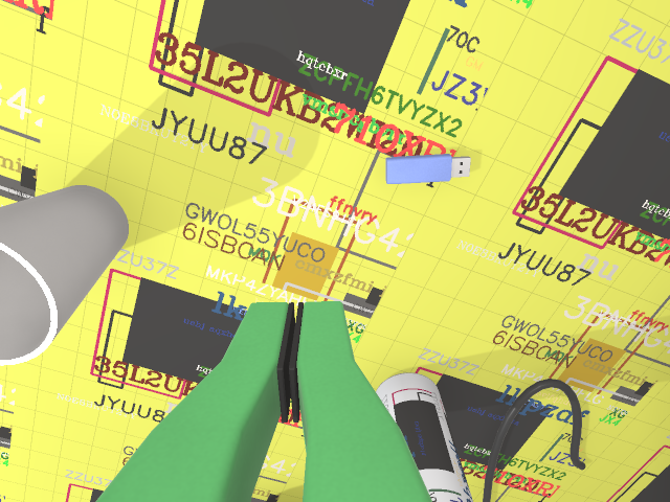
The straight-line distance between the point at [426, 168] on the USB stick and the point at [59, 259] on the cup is 206 mm.
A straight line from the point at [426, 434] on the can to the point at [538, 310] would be 125 mm long.
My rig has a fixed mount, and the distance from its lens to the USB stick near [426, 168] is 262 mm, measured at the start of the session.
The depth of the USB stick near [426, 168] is 262 mm.
